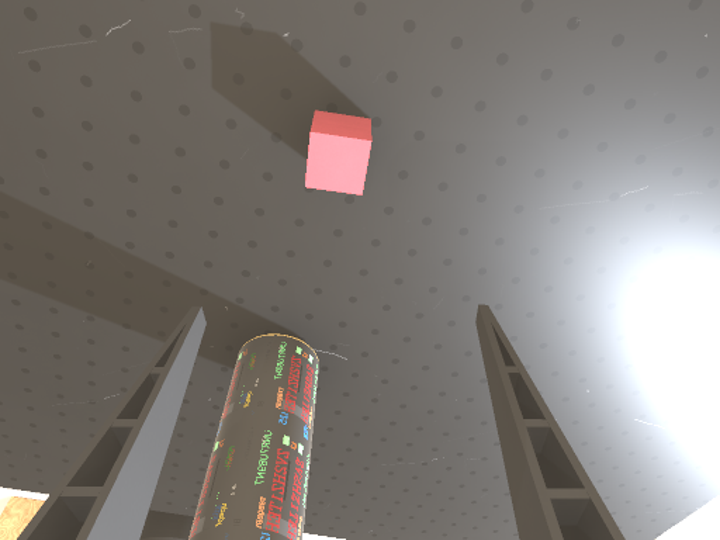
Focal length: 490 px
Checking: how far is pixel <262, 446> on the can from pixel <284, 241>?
108 mm

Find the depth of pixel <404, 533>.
478 mm

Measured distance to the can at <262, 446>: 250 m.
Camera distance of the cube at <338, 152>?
213 mm

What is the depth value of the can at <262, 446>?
I think there's been a mix-up: it looks like 248 mm, not 250 m.

